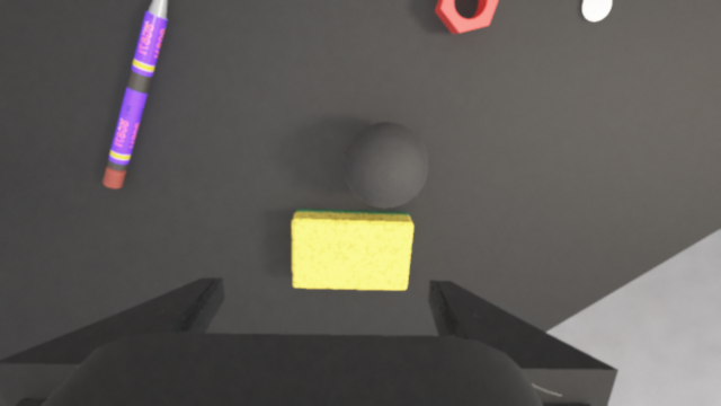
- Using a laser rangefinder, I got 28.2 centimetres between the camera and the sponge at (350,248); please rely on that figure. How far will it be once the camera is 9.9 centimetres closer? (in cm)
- It works out to 18.3 centimetres.
